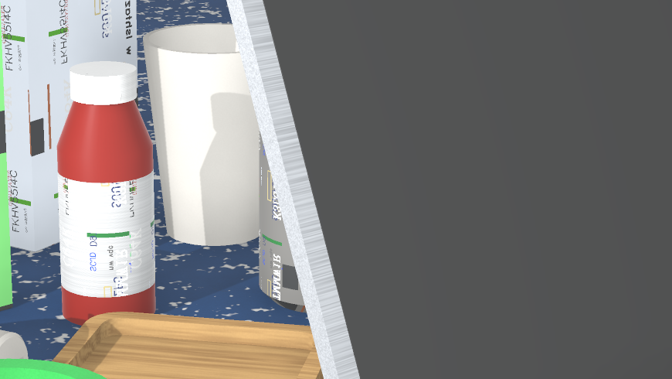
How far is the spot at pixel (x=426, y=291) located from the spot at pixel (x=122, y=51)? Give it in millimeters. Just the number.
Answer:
370
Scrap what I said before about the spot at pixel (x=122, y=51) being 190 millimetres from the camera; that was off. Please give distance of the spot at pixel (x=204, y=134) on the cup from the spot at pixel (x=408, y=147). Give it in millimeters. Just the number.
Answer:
289
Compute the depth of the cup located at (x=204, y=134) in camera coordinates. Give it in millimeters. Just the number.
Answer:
919
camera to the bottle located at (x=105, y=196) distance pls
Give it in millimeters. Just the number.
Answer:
813
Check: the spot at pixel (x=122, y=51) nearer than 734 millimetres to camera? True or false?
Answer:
false
